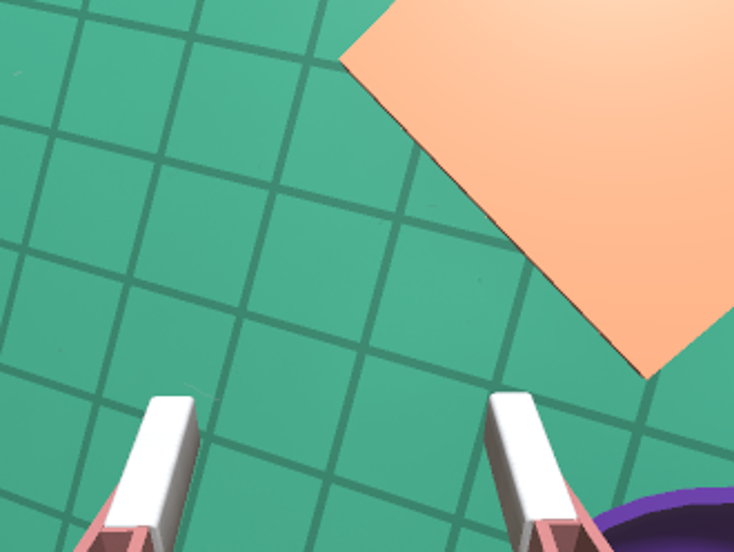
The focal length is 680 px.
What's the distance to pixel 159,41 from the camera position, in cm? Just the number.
18.3
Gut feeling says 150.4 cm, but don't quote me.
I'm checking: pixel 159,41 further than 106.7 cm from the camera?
No.
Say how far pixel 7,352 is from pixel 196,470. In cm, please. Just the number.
6.4
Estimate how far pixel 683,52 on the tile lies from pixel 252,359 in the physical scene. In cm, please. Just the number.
12.2
